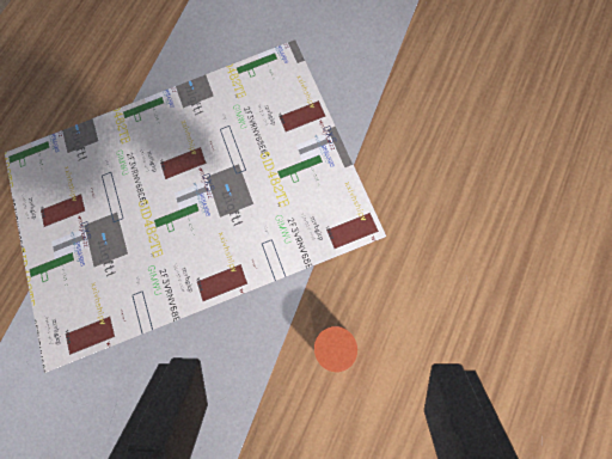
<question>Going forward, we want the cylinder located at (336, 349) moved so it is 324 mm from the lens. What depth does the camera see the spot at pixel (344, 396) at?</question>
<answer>Estimated at 276 mm.</answer>
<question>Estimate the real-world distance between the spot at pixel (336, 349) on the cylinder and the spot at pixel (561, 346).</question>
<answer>Just about 169 mm.</answer>
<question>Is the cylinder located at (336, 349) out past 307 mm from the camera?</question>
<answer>No.</answer>
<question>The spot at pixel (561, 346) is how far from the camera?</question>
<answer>273 mm.</answer>
